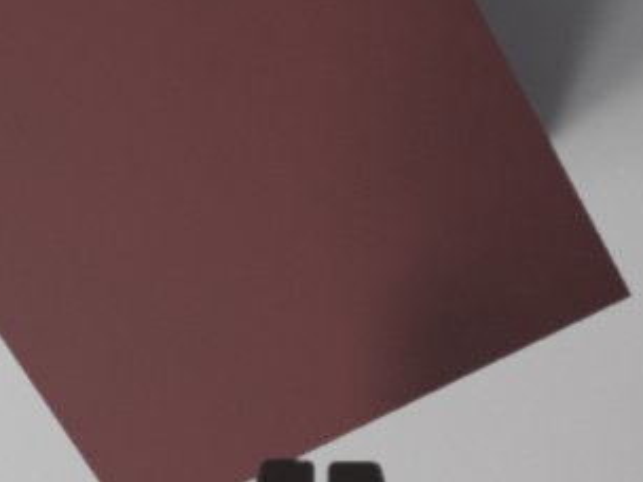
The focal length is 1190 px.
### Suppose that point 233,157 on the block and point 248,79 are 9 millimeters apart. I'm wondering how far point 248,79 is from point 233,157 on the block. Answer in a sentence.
The Euclidean distance from point 233,157 on the block to point 248,79 measures 9 millimeters.

